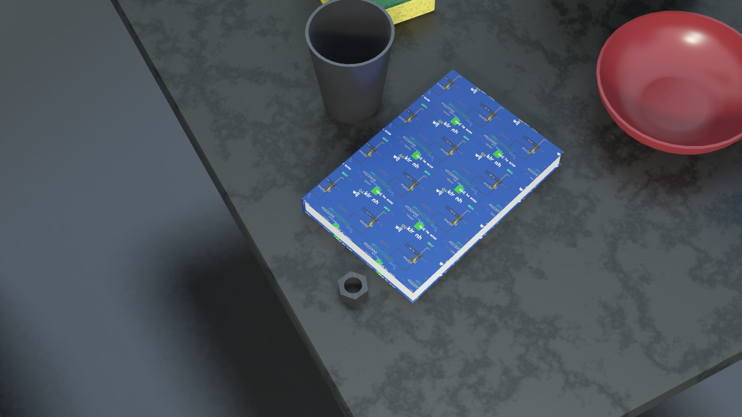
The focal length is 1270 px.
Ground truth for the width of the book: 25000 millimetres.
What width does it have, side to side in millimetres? Roughly 147 millimetres. The 25000 millimetres figure must have the wrong number or unit.
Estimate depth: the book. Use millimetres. 1206 millimetres
